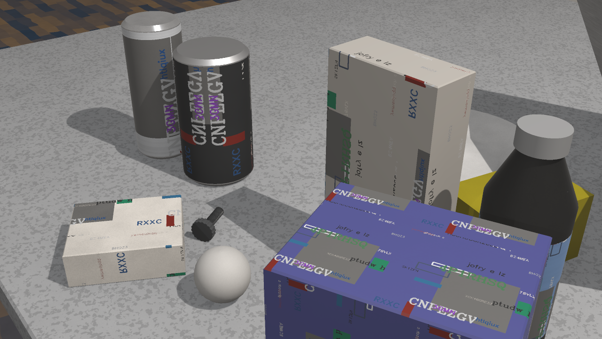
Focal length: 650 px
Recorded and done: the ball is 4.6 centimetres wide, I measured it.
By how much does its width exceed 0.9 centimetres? 3.7 centimetres.
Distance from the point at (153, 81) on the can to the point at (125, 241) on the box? 21.2 centimetres.
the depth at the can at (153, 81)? 70.8 centimetres.
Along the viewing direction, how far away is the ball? 52.1 centimetres.
